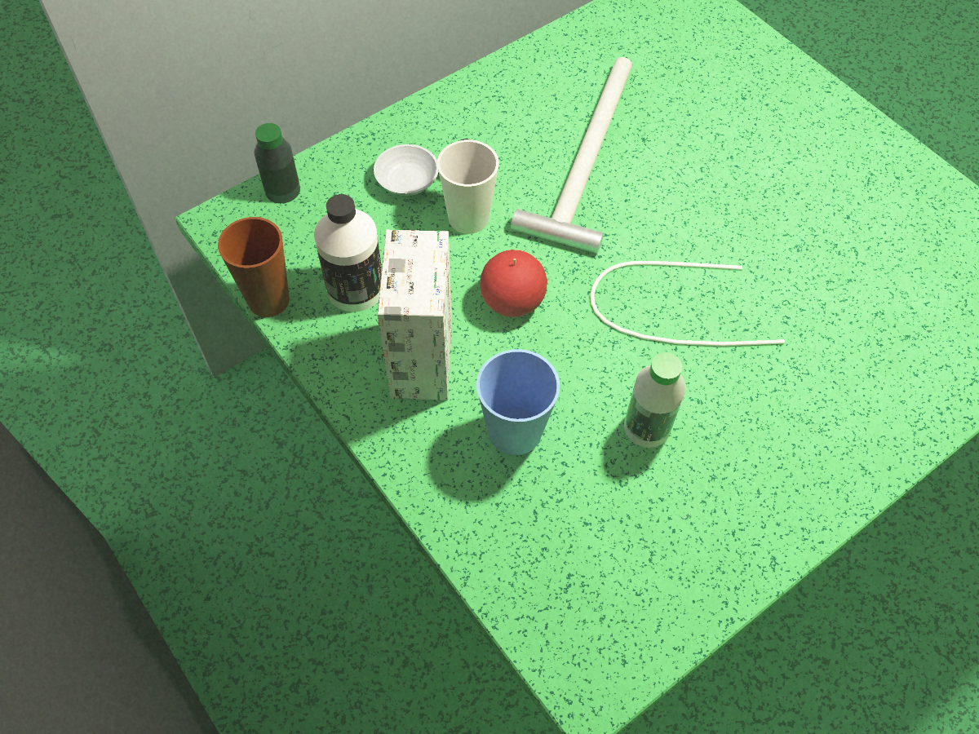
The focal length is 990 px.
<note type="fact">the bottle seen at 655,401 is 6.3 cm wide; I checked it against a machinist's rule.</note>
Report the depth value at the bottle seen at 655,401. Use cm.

128 cm from the camera.

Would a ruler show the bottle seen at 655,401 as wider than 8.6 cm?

No.

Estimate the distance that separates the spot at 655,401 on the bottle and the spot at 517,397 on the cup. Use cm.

Straight line: 20.6 cm.

